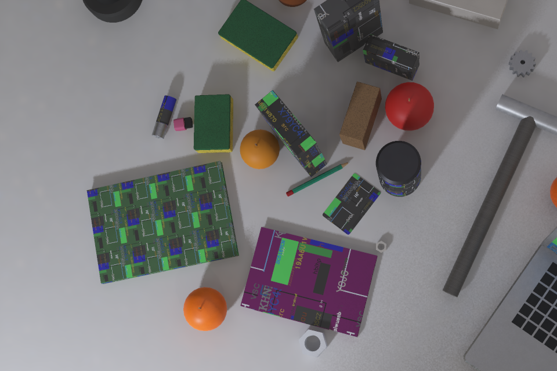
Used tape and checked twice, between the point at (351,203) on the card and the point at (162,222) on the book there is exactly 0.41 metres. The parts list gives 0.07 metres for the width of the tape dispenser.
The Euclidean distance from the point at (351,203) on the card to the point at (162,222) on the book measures 0.41 metres.
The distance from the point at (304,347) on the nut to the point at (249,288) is 0.17 metres.
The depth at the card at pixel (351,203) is 1.96 metres.
